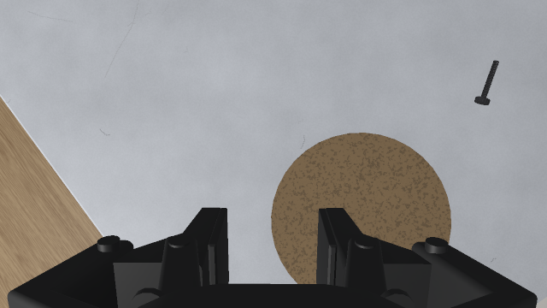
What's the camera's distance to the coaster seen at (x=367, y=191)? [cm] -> About 21.1 centimeters.
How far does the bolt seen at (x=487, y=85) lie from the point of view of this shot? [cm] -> About 20.5 centimeters.
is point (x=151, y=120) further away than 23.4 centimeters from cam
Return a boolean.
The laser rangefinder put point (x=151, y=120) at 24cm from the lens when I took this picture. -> True.
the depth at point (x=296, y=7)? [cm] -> About 23.3 centimeters.
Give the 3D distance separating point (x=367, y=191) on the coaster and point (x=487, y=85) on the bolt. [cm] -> About 9 centimeters.
